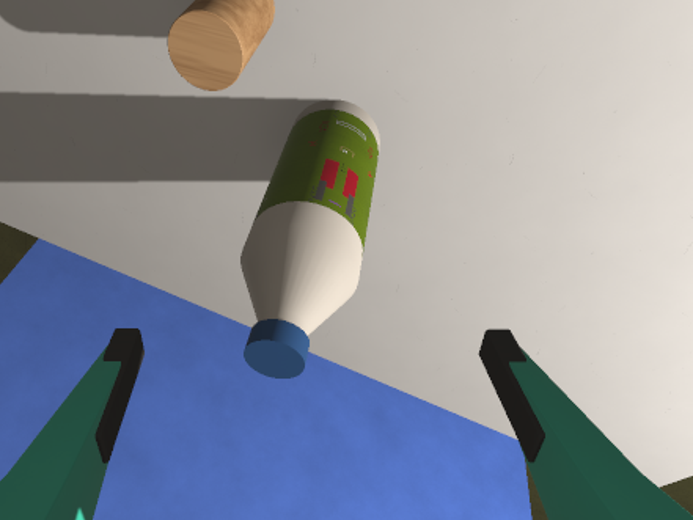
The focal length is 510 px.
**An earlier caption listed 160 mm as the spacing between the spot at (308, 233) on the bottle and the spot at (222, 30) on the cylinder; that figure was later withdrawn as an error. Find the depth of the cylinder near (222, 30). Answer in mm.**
265

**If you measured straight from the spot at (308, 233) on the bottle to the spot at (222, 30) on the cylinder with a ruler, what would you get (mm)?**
115

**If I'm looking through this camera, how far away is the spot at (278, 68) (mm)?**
354

